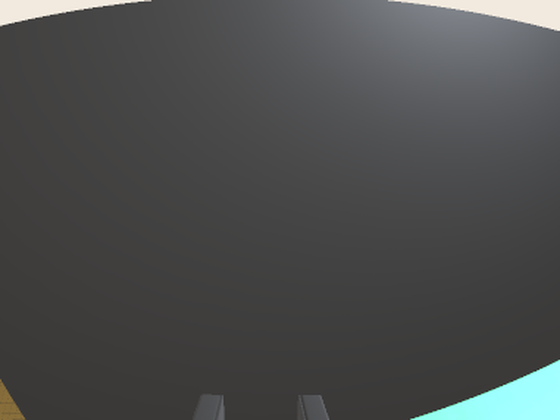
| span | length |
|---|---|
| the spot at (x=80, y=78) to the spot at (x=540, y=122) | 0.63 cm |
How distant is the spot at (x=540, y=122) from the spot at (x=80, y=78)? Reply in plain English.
0.63 cm can't be right. It looks like about 82.9 cm.
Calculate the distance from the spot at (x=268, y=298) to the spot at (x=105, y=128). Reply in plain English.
I'd say 40.5 cm.
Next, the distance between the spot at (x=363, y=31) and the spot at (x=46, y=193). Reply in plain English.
Straight line: 53 cm.
